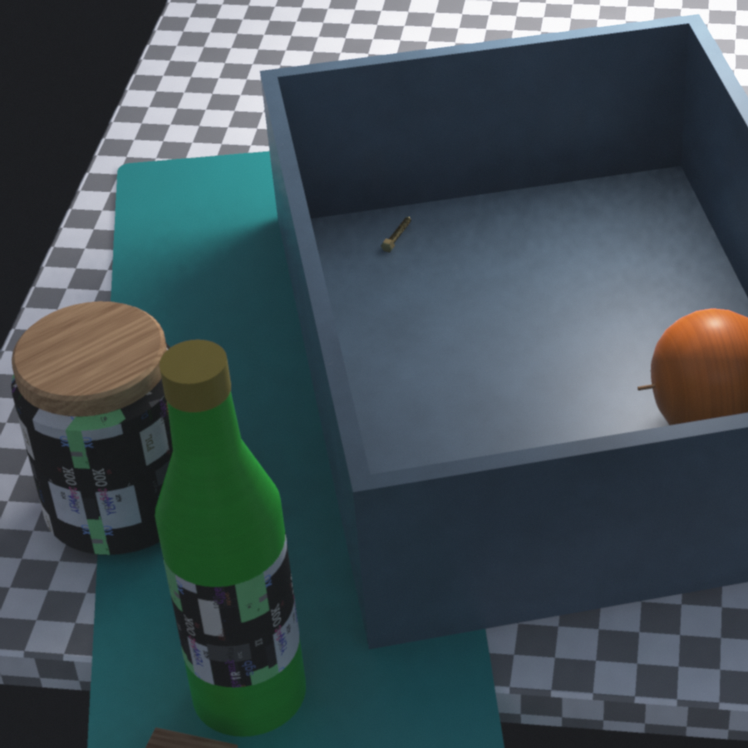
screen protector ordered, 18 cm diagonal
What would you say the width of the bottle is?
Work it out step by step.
Distance from the camera ≈ 87.7 cm
Endpoints: (161, 549), (283, 525)
Size in the image = √((283 − 161)² + (549 − 525)²) = 124 px
Focal length ≈ 1840 px
Physical size = distance from the camera × size in the image ÷ focal length = 87.7 × 124 ÷ 1840 = 5.9 cm
